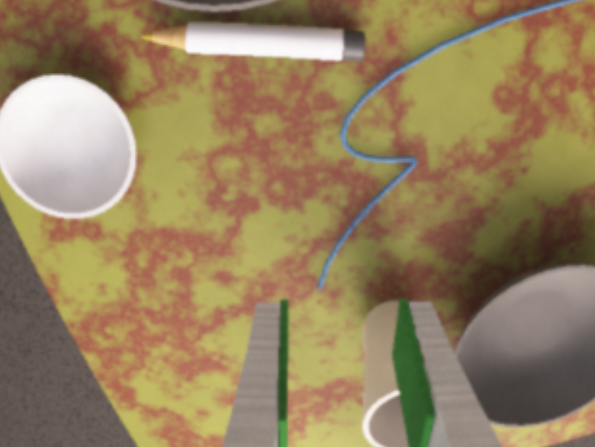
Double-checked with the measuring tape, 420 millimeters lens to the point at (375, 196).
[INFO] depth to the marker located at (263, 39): 349 millimeters.
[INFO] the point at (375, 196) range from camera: 420 millimeters.
